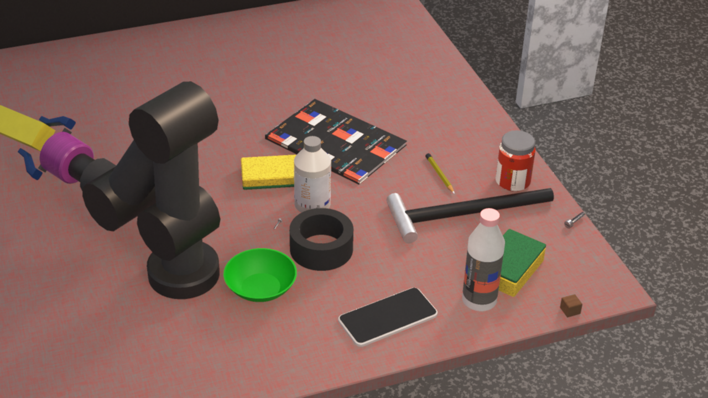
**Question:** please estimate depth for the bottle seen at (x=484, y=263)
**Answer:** 6.2 feet

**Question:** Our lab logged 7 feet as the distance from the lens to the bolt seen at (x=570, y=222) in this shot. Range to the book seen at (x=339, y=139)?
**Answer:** 7.6 feet

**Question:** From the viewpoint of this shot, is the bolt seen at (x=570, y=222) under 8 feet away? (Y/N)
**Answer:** Y

